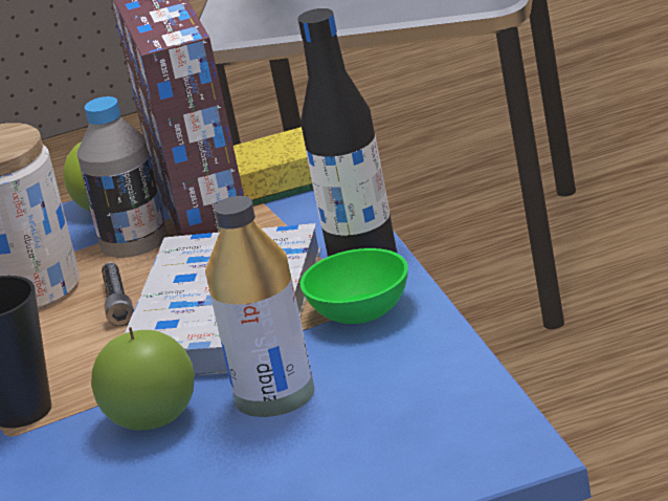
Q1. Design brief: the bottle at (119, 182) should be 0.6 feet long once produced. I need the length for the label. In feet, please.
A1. around 0.5 feet

